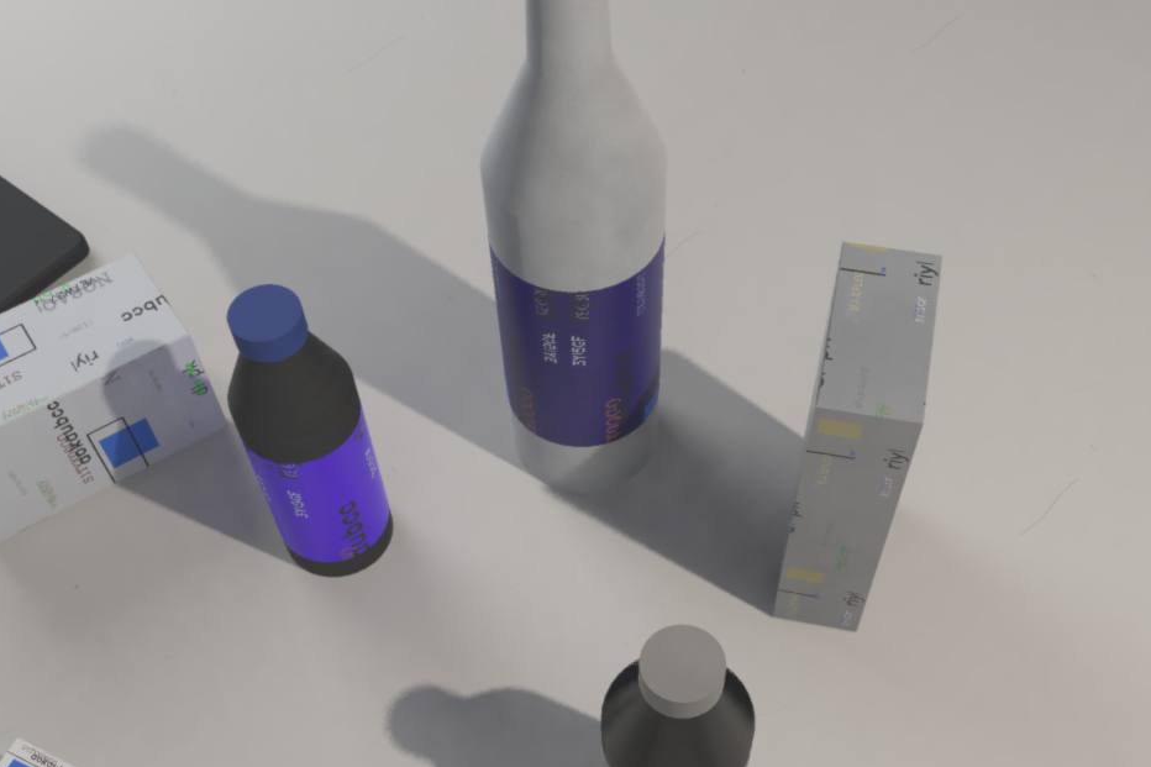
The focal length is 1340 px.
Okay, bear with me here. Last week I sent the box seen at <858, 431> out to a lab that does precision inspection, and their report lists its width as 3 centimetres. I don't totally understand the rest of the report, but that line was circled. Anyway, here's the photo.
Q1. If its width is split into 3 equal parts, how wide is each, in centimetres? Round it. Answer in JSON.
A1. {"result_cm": 1}

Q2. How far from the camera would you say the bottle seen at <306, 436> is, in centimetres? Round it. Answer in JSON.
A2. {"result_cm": 41}

